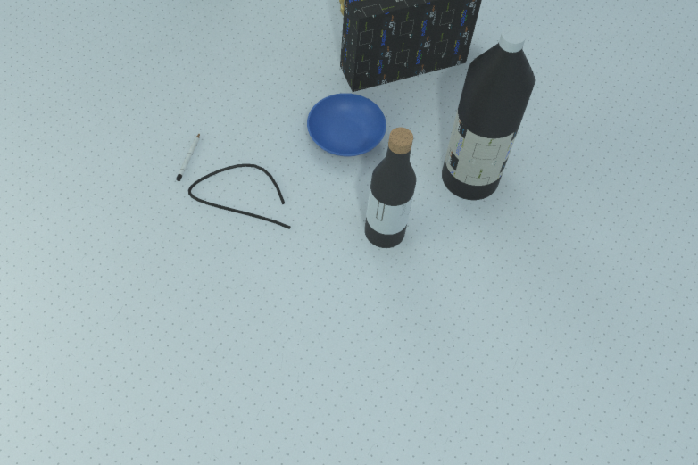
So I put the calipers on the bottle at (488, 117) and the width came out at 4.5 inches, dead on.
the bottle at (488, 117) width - 4.5 inches
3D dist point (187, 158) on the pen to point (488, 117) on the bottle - 25.1 inches
